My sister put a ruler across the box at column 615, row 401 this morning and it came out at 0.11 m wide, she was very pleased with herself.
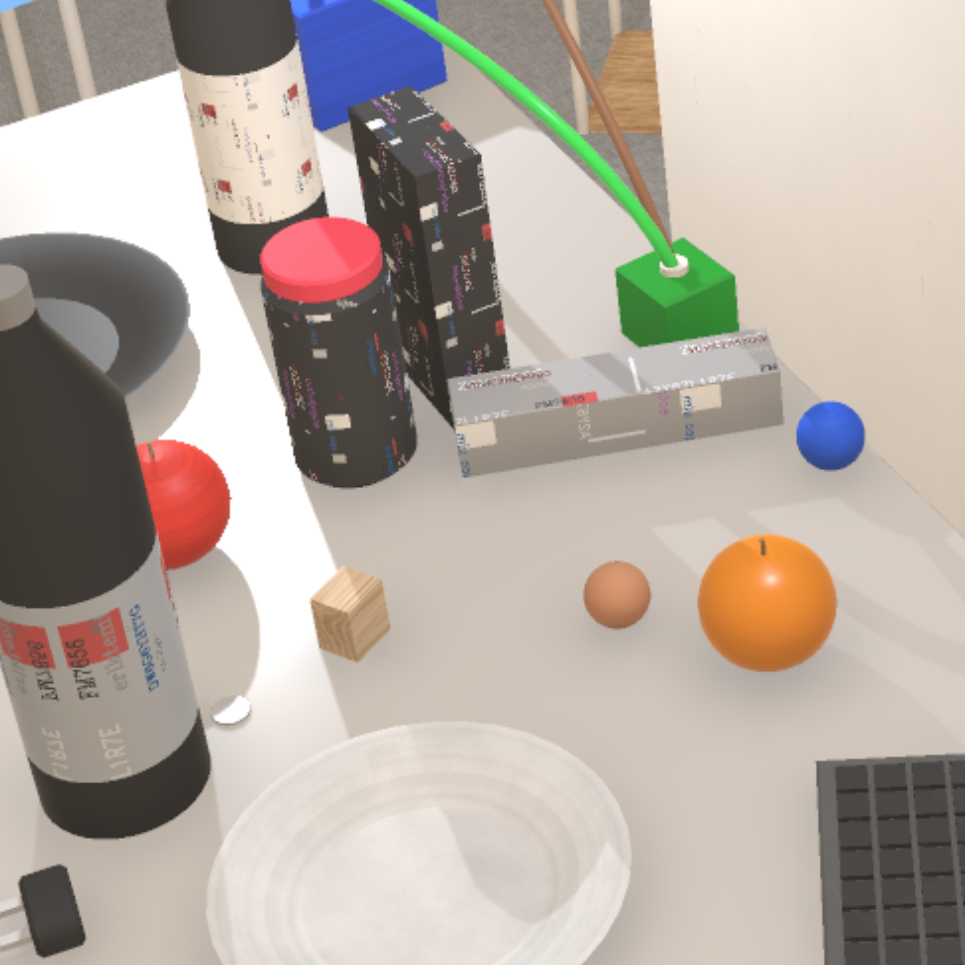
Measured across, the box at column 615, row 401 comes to 0.11 m.
